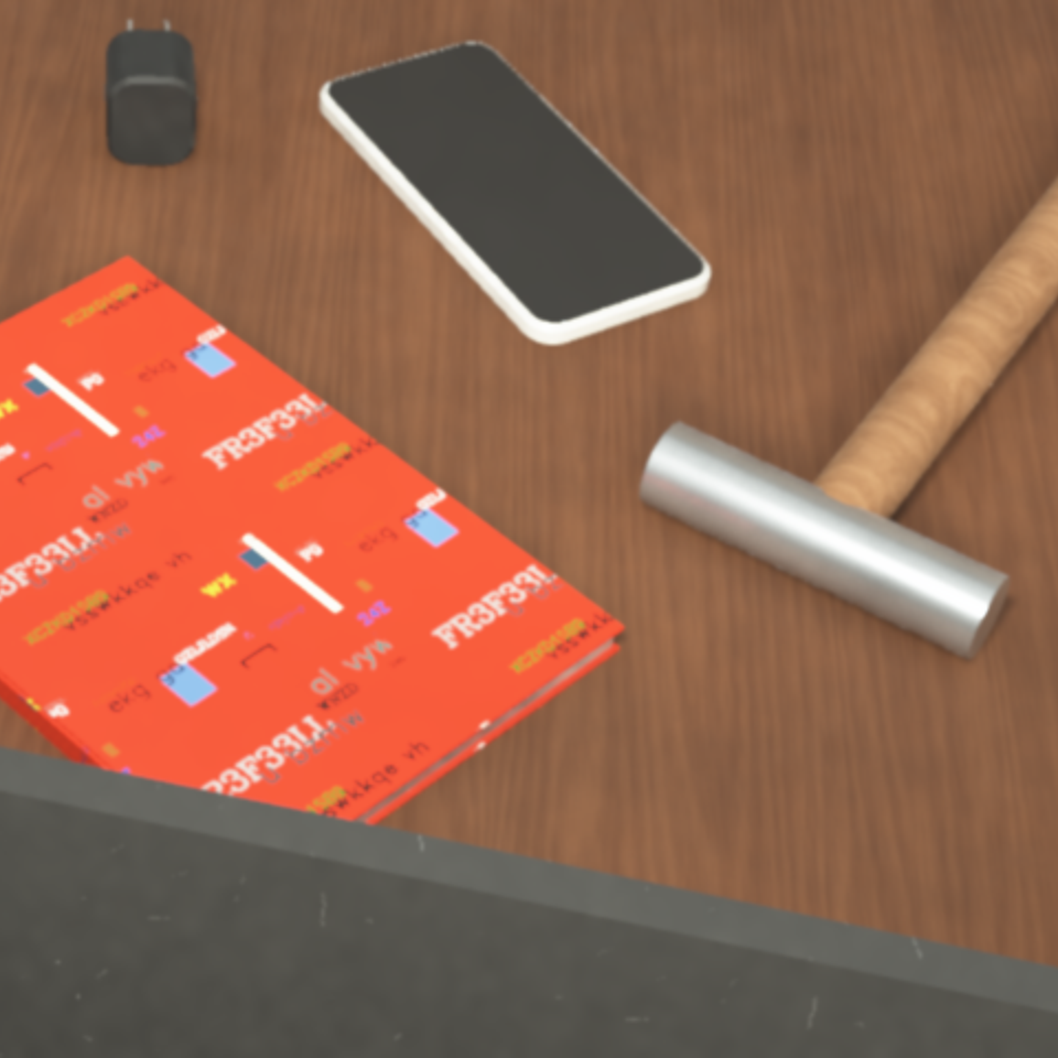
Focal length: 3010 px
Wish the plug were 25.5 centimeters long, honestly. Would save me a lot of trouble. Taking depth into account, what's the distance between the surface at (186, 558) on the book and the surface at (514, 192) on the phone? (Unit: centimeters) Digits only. 21.1
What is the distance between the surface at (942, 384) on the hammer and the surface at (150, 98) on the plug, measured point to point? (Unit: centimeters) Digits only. 27.7
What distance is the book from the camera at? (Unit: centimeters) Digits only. 87.6
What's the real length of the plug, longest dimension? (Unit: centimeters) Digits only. 4.5
